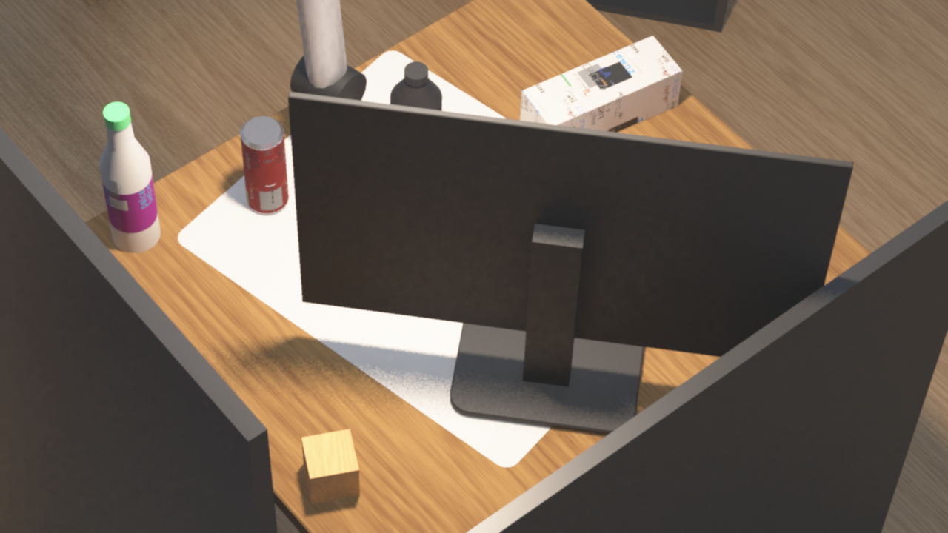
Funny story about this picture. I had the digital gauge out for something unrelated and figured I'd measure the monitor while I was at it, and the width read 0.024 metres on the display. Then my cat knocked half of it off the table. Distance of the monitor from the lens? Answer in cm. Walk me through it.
0.024 metres can't be right, so I'll go by the picture.
Real size ≈ 56.1 cm
Edges: (299, 244), (793, 306)
Apparent size = √((793 − 299)² + (306 − 244)²) = 498 px
Focal length ≈ 2230 px
Distance from the camera = focal length × real size / apparent size = 2230 × 56.1 / 498 = 251.2 cm
